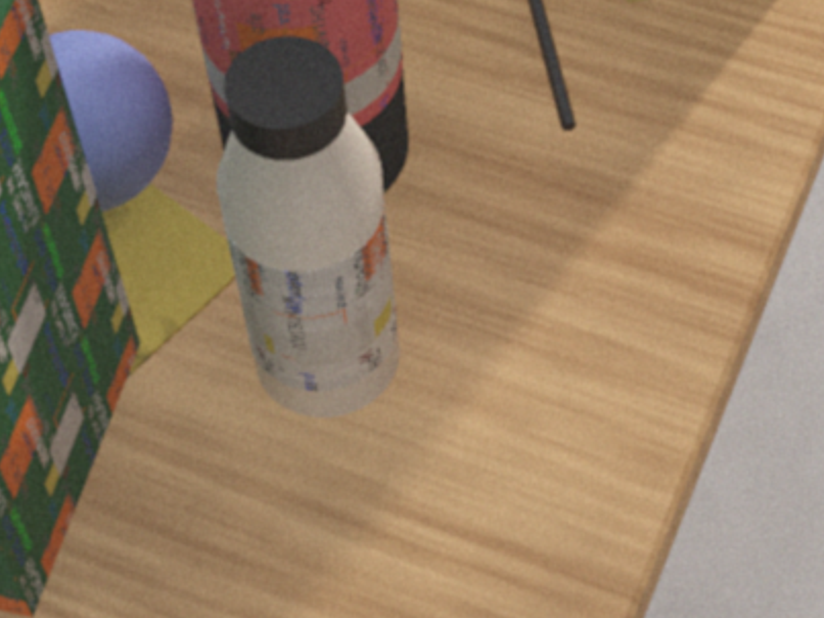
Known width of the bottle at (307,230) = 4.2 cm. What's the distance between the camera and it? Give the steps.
Real span = 4.2 cm (given)
Edge pixels: (228, 238), (386, 215)
Apparent span = sqrt((386 - 228)**2 + (238 - 215)**2) = 160 px
Focal length ~ 2020 px
Depth = focal length * real span / apparent span = 2020 * 4.2 / 160 = 53.0 cm
